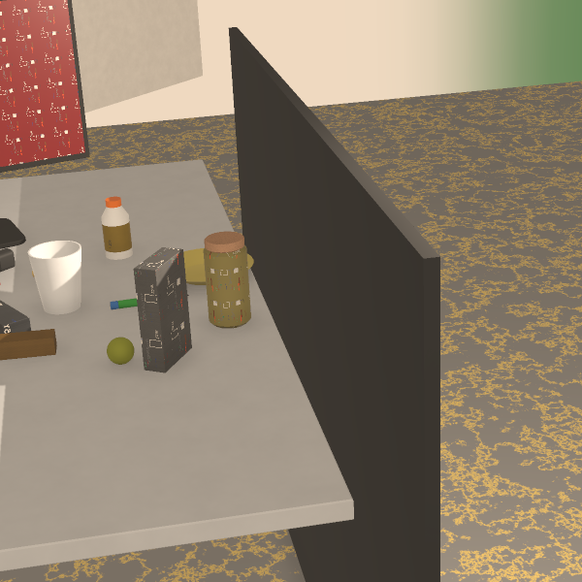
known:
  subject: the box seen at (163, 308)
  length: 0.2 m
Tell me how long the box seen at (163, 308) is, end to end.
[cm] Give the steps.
Actual size ≈ 20.0 cm (as stated)
There's nothing to calculate: the length is 20.0 cm.
